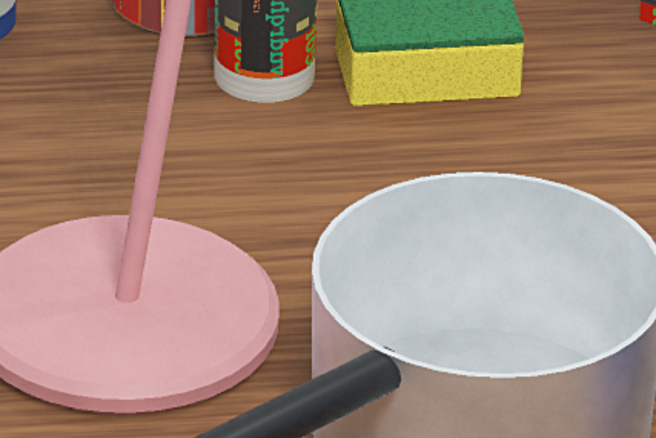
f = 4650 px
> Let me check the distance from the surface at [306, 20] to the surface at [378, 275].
About 0.24 m
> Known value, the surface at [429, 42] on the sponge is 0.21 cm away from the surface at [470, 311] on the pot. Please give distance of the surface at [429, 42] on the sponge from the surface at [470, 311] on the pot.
It looks closer to 0.21 m, so I'd double-check that 0.21 cm.
